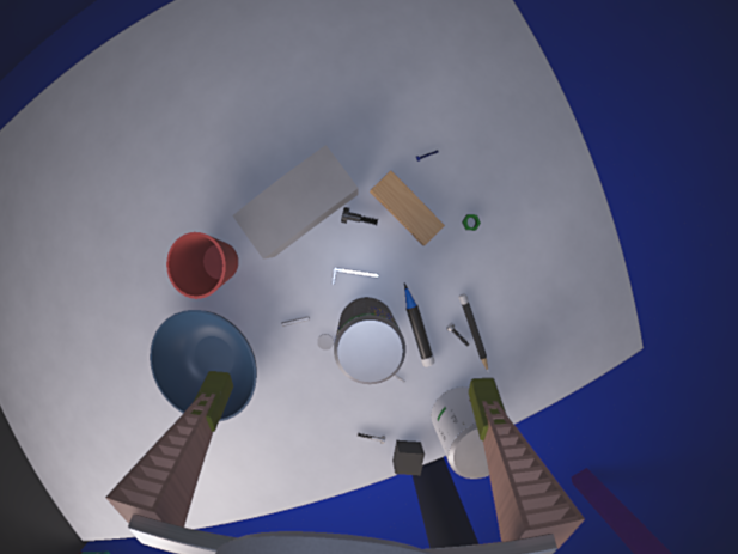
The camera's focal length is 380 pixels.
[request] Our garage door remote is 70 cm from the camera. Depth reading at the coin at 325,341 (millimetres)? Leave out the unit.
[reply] 455
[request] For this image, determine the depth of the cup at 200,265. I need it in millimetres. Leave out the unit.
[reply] 431
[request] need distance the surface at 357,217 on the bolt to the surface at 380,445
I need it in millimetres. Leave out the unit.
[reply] 298
